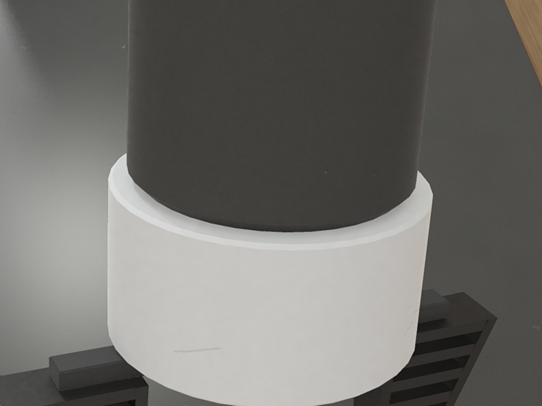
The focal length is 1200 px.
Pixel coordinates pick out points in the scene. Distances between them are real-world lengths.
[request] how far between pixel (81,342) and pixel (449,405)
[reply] Looks like 228 millimetres.
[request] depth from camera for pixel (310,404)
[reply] Close to 291 millimetres.
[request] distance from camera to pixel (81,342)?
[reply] It's about 542 millimetres away.
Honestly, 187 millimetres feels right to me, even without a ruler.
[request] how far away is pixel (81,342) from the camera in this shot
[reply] It's about 542 millimetres away.
